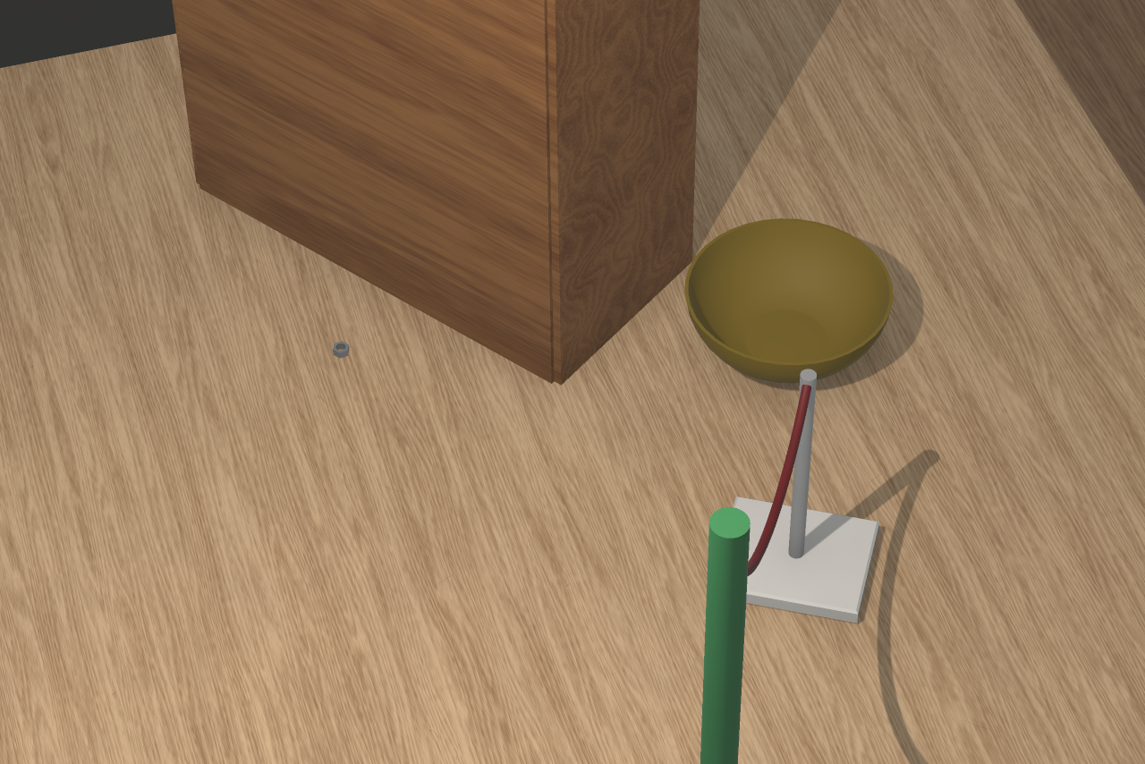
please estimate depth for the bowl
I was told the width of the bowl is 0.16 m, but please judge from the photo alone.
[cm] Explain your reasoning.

True size ~ 17.5 cm
Edges: (686, 300), (892, 300)
Apparent size = 892 - 686 = 206 px
Focal length ~ 3040 px
Distance from the camera = focal length * true size / apparent size = 3040 * 17.5 / 206 = 258.3 cm
